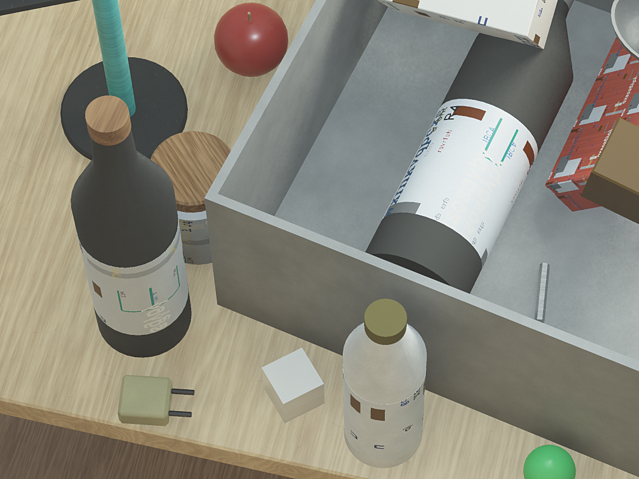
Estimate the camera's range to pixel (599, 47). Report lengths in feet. 6.2 feet
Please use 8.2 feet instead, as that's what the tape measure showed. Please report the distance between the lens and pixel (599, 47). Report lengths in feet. 8.2 feet
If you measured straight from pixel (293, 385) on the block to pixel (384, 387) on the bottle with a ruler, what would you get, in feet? 0.6 feet
